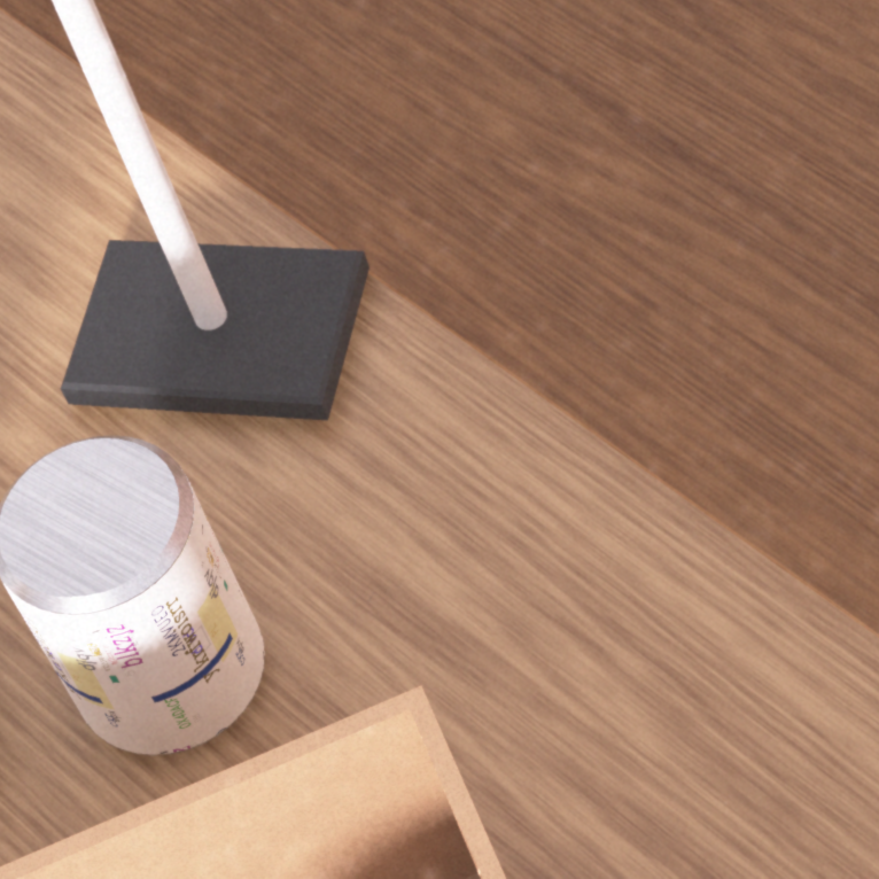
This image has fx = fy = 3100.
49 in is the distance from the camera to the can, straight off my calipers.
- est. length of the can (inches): 6
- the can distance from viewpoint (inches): 49
